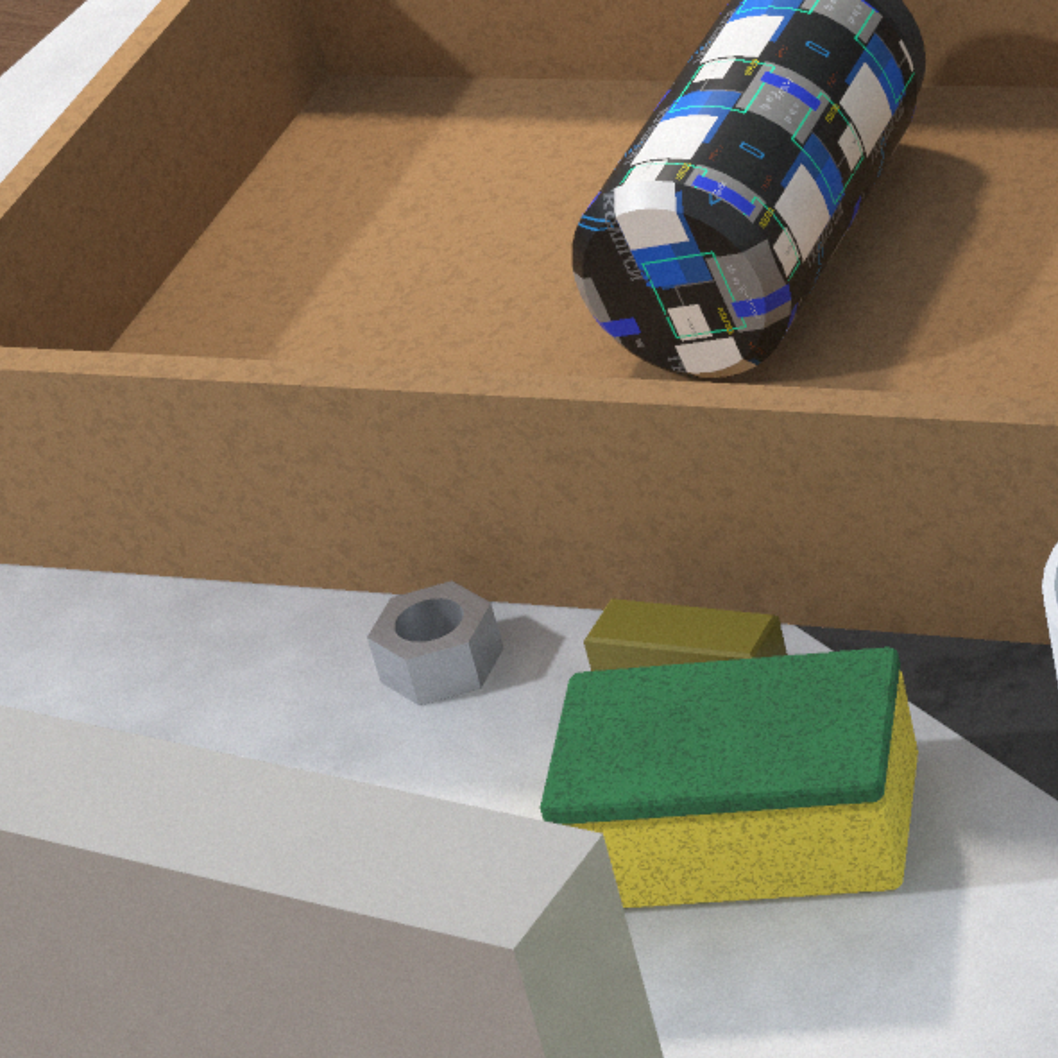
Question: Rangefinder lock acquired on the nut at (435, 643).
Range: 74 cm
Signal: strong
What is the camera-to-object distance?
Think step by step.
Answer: Depth = 74.0 cm, as given
So the depth is 74.0 cm.
